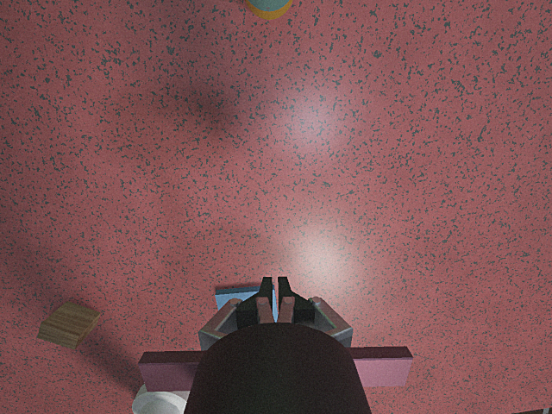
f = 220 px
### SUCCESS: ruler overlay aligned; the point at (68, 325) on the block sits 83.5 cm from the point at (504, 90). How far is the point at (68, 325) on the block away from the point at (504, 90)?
83.5 cm, going by the figure you gave.

